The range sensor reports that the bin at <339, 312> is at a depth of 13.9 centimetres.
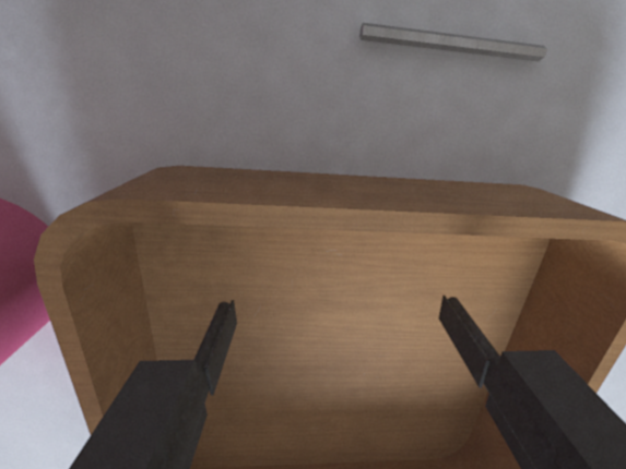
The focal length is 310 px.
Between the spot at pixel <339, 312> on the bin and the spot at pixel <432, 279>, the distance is 4.4 centimetres.
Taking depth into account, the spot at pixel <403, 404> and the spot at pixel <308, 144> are 14.7 centimetres apart.
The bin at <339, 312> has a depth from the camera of 13.9 centimetres.
